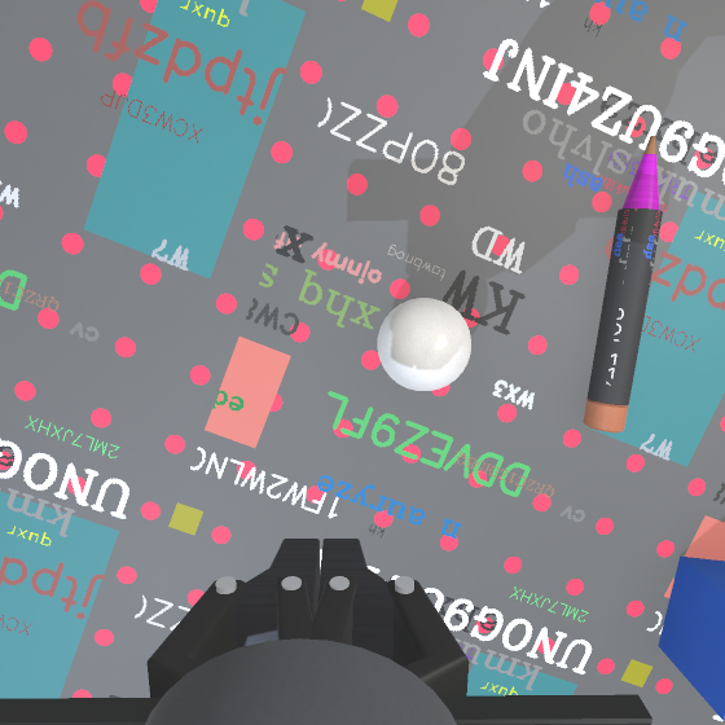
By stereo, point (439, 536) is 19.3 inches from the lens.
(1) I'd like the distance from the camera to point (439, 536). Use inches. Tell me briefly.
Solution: The camera is 19.3 inches from point (439, 536).
